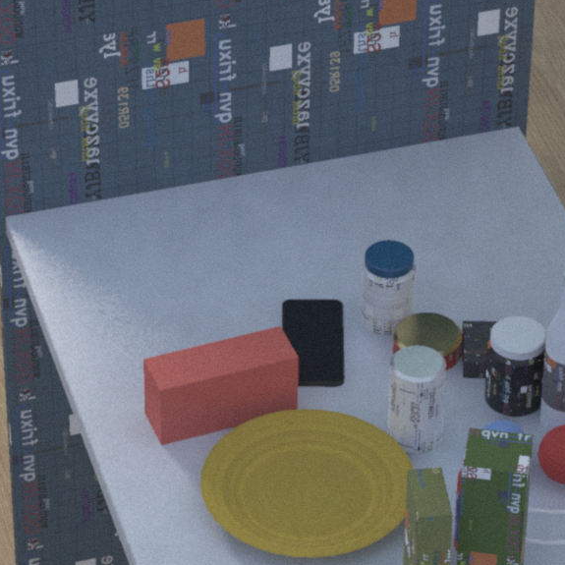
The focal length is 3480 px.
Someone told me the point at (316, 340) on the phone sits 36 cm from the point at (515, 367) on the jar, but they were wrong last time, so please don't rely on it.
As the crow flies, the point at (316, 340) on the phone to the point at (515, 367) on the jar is 28 cm.
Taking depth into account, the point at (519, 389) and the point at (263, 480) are 33 cm apart.
